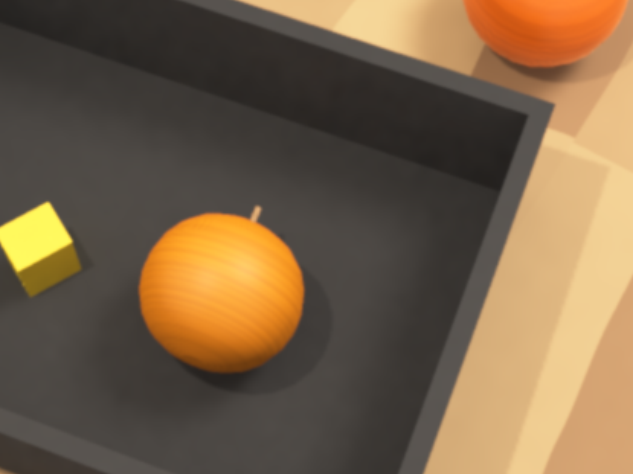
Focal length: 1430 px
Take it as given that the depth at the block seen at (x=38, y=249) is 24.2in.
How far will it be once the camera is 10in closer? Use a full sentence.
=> That would be 14.2in.
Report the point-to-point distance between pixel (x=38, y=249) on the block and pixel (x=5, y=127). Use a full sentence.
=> The vector from pixel (x=38, y=249) on the block to pixel (x=5, y=127) has a length of 3.4in.
